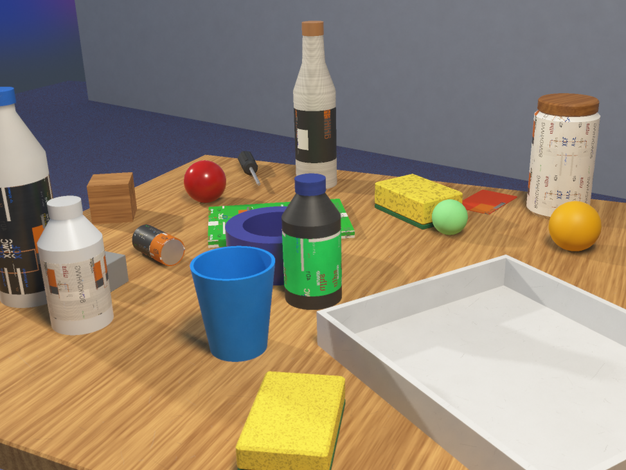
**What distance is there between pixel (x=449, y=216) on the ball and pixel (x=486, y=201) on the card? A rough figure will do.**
approx 15 cm

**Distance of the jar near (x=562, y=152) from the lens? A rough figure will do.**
Its depth is about 91 cm.

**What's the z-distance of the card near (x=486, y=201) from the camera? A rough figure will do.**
Looks like 102 cm.

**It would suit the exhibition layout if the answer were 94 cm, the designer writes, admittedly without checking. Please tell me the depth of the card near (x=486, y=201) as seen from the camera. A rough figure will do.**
It's roughly 102 cm from the lens.

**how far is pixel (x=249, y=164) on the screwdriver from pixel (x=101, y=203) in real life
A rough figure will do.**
They're about 26 cm apart.

